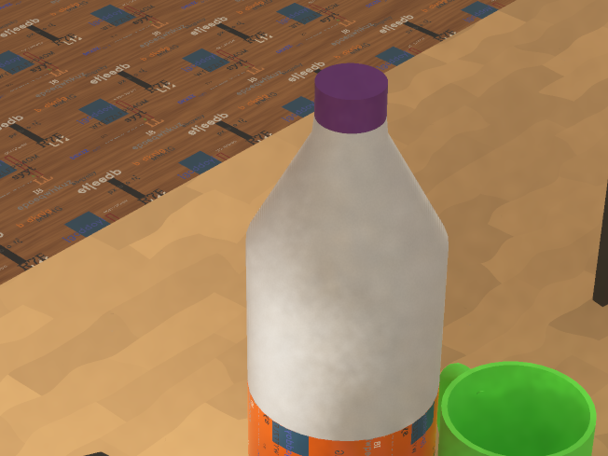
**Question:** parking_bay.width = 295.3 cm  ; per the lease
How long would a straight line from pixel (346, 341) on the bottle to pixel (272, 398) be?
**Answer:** 5.5 cm

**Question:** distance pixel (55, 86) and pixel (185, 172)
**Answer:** 31.4 cm

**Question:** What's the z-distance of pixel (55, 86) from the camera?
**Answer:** 273.2 cm

